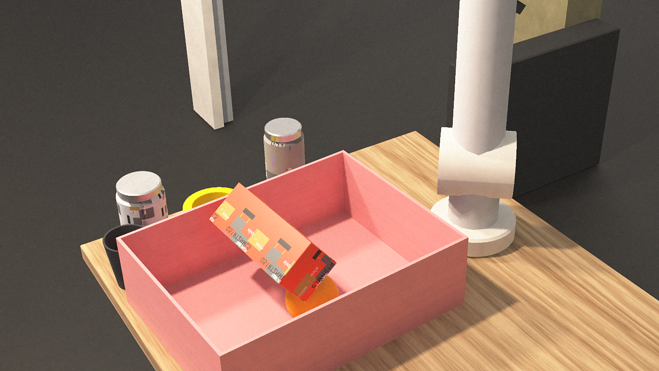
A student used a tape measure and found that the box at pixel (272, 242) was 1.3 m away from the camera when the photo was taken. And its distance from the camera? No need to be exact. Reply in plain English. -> That's 1.3 m.
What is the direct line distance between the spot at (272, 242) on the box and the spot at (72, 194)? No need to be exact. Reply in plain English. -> Straight line: 1.8 m.
